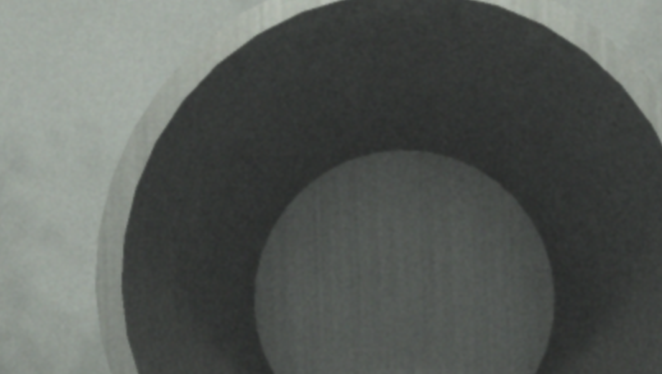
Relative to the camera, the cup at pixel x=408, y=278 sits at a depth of 447 millimeters.
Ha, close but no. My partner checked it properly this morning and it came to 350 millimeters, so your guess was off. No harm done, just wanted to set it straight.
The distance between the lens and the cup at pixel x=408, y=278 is 350 millimeters.
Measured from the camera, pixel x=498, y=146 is 332 millimeters away.
